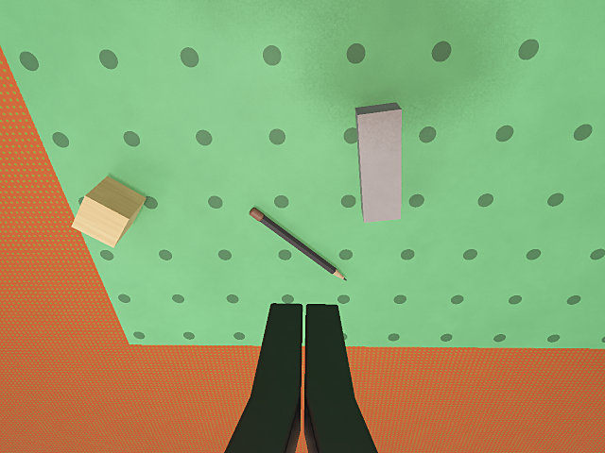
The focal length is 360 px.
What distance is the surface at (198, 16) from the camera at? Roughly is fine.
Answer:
0.24 meters.
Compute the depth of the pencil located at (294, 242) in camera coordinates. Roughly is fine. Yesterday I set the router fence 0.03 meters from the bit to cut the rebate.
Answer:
0.33 meters.
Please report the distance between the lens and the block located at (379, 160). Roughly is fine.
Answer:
0.27 meters.
